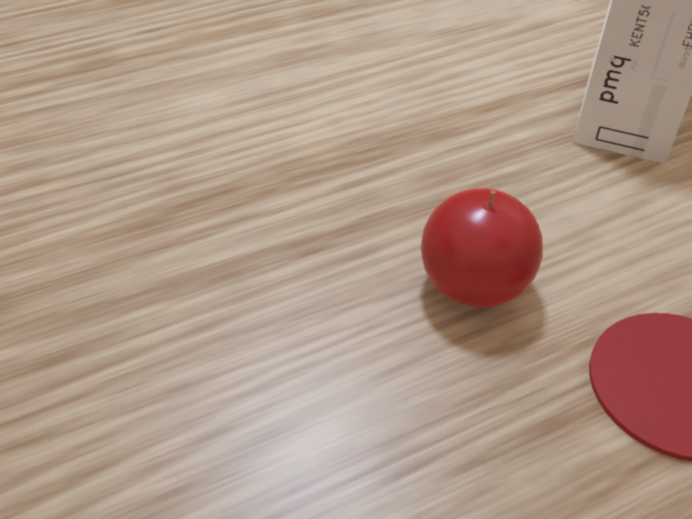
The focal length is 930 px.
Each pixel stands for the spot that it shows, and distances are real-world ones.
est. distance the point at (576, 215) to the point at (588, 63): 0.193 m.
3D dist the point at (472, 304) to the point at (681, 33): 0.232 m.
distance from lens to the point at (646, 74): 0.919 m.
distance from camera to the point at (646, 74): 0.919 m.
